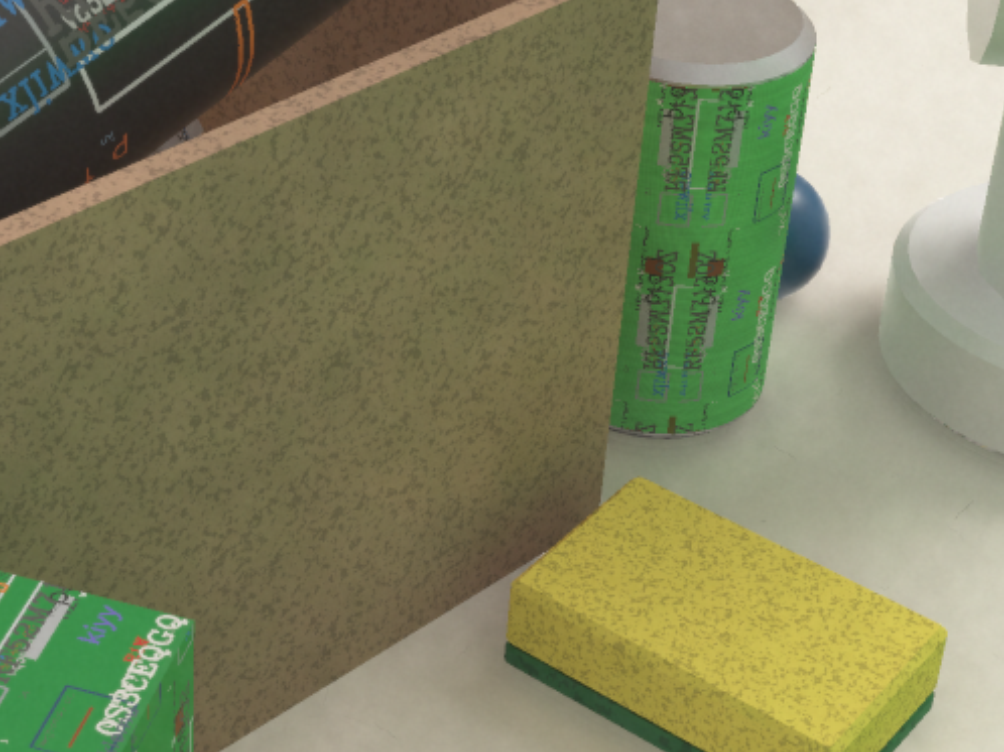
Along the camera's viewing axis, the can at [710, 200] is 65.3 cm out.
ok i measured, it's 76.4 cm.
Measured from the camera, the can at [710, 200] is 76.4 cm away.
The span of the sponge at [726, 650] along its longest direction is 11.1 cm.
